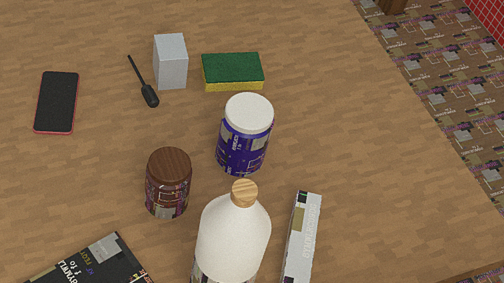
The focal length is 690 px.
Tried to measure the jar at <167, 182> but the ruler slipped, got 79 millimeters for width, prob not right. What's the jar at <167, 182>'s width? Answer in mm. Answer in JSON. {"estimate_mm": 67}
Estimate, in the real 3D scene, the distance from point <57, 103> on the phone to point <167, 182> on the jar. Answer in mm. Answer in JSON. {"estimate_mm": 313}
